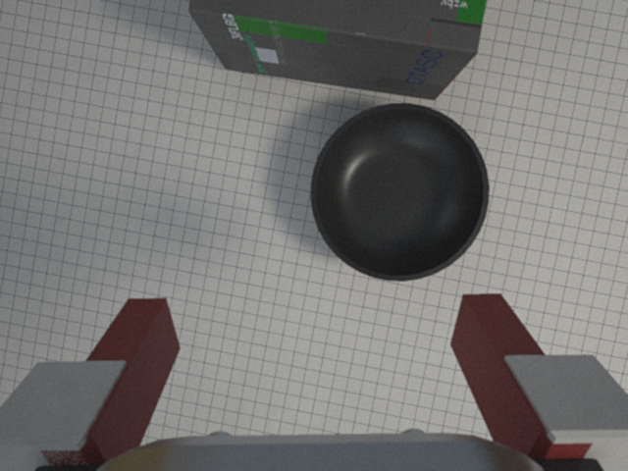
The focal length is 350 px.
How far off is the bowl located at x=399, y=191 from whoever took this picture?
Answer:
around 202mm
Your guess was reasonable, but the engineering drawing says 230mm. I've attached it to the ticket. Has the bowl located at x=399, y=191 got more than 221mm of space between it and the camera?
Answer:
yes
